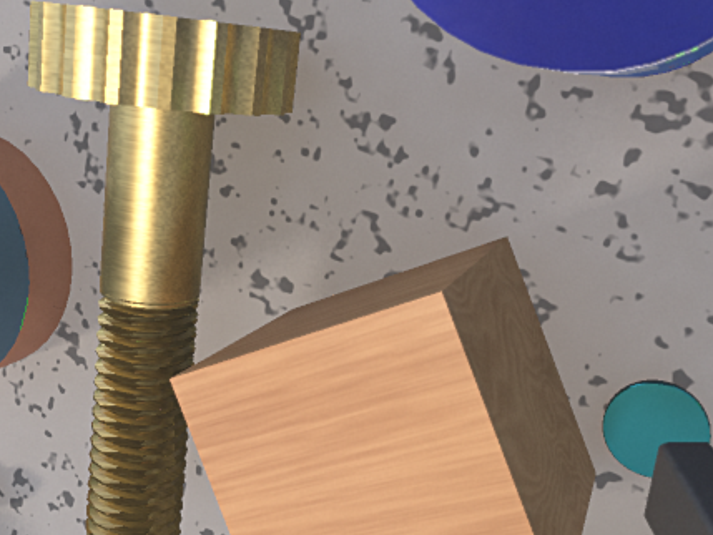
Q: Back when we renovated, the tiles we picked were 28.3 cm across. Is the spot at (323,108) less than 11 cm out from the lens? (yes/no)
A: no
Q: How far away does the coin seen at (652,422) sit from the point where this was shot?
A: 16.1 cm
